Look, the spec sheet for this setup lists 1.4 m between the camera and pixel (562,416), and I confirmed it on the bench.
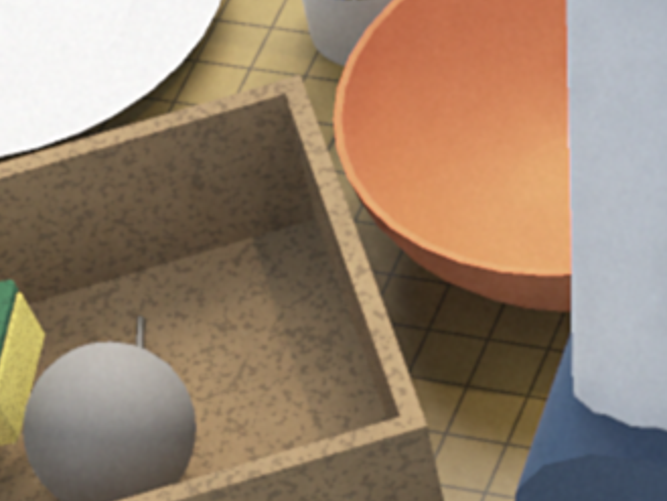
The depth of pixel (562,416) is 1.4 m.
